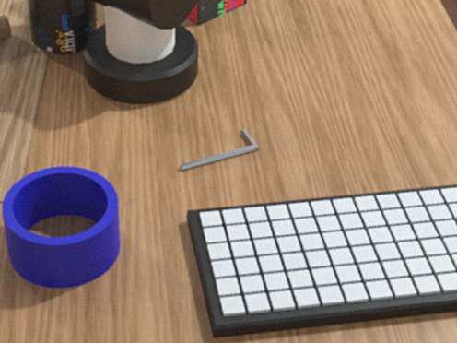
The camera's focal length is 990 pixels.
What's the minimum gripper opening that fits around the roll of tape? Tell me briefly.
Looks like 87 mm.
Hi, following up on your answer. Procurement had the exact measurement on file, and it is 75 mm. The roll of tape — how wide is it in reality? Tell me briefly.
75 mm
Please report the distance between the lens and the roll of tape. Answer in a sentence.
The camera is 653 mm from the roll of tape.
